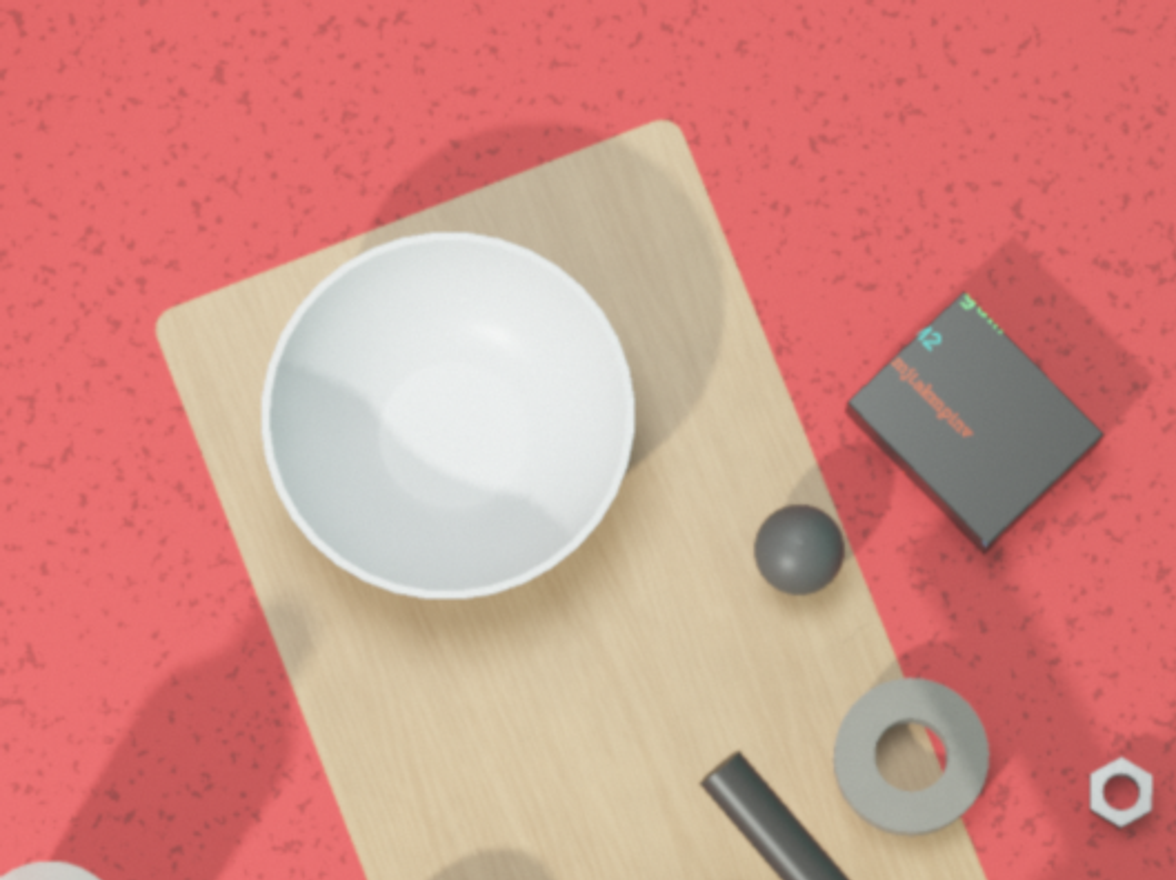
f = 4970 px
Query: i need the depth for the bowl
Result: 2.18 m
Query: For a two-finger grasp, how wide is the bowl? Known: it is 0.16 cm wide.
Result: I think there's been a mix-up: it looks like 0.16 m, not 0.16 cm.
